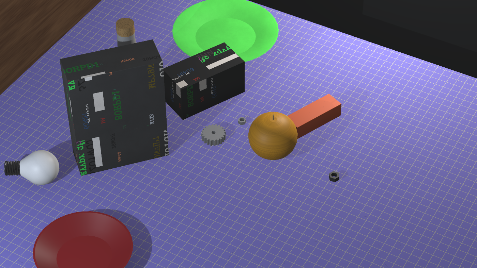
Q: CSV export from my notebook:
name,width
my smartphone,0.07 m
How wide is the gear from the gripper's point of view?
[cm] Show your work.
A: Distance ≈ 198.3 cm
Edge pixels: (201, 135), (225, 135)
Span in the image = 225 − 201 = 24 px
Focal length ≈ 1140 px
True span = distance × span in the image / focal length = 198.3 × 24 / 1140 = 4.2 cm
